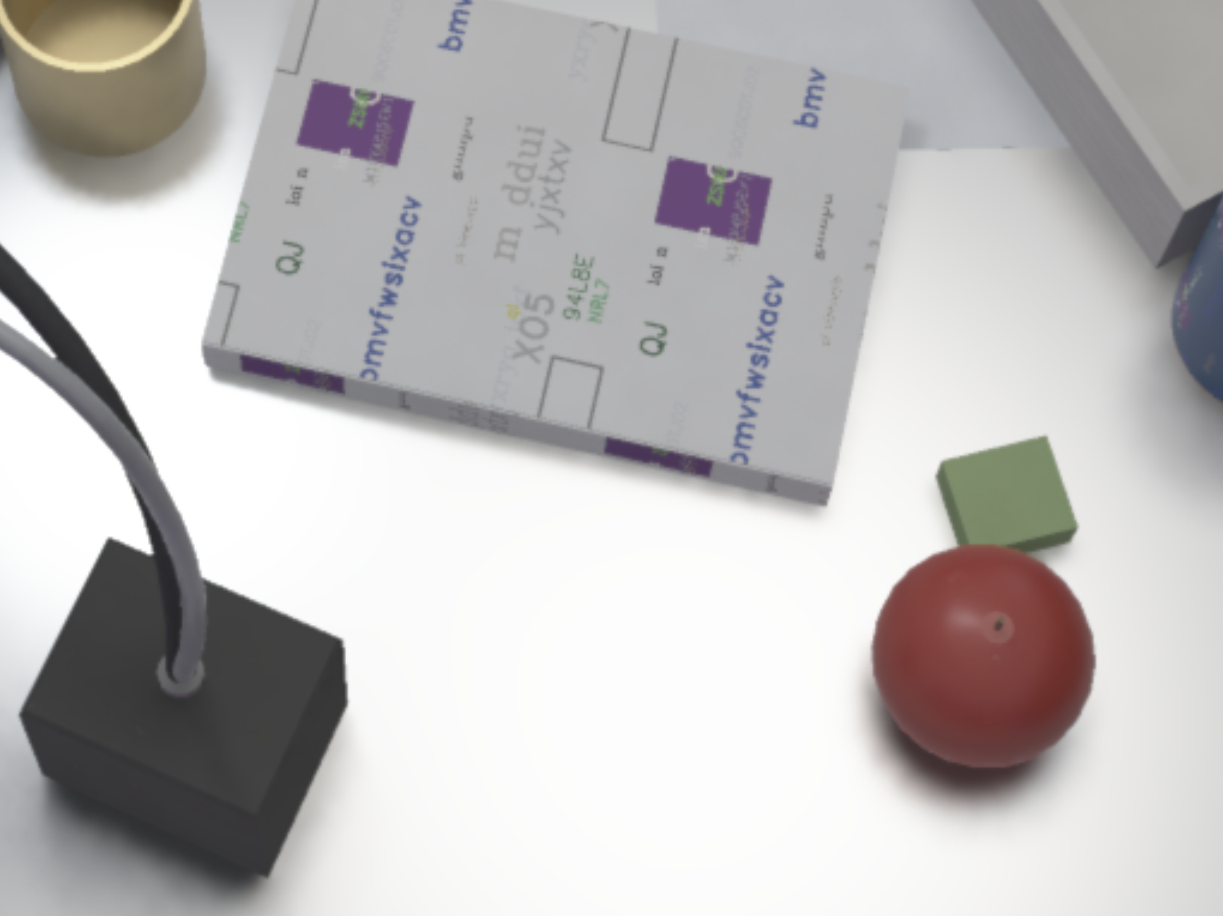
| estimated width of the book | 17 centimetres. |
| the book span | 24 centimetres. |
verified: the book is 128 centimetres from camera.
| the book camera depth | 128 centimetres. |
